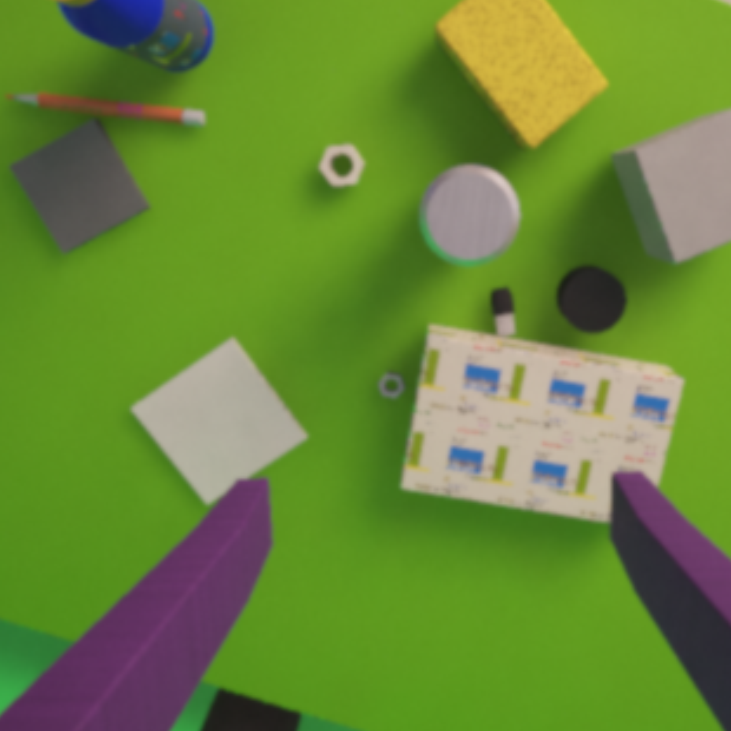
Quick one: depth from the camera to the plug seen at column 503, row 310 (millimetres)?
Approximately 508 millimetres.
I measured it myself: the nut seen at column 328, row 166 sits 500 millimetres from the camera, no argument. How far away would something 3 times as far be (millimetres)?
It works out to 1500 millimetres.
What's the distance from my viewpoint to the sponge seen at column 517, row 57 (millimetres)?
The camera is 446 millimetres from the sponge seen at column 517, row 57.
